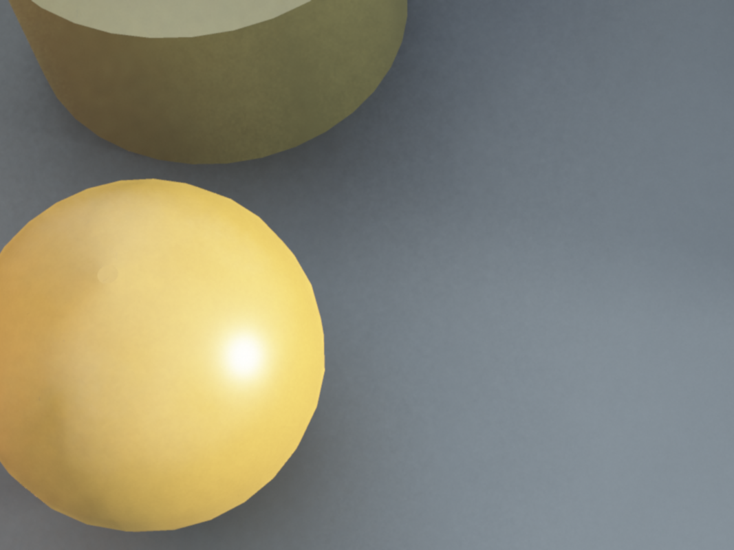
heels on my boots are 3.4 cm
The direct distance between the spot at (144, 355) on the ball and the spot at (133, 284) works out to 1.2 cm.
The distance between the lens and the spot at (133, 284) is 18.2 cm.
